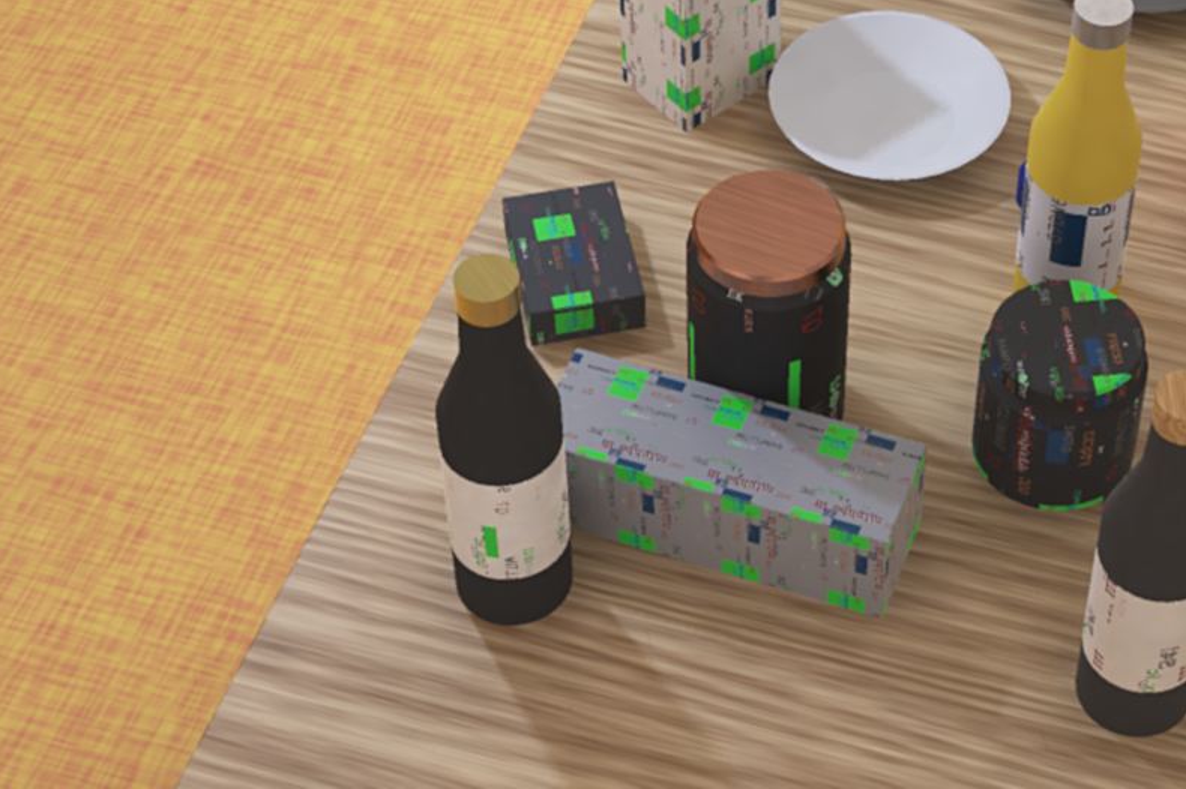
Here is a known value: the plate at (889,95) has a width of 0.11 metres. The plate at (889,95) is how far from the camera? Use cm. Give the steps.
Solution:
Actual size = 11.0 cm (from the question)
Edges: (769, 95), (1009, 95)
Size in pixels = 1009 − 769 = 240 px
Focal length ≈ 2800 px
Depth = focal length × actual size ÷ size in pixels = 2800 × 11.0 ÷ 240 = 128.3 cm
